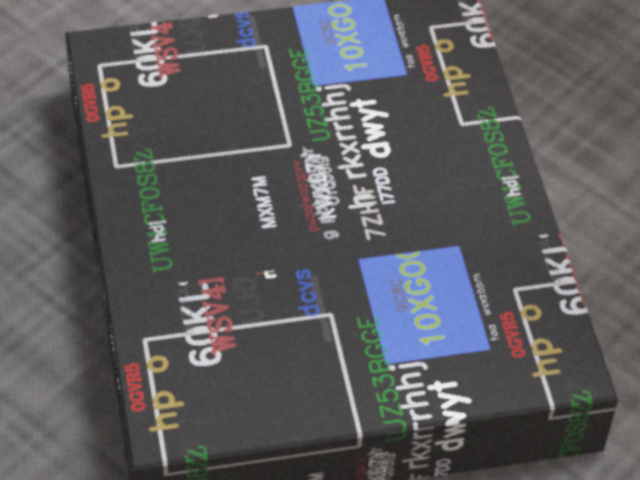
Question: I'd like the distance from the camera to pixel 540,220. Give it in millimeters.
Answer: 472

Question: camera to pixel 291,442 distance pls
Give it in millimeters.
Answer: 428

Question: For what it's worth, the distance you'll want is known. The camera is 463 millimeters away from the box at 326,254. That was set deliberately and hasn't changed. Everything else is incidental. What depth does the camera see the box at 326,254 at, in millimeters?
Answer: 463

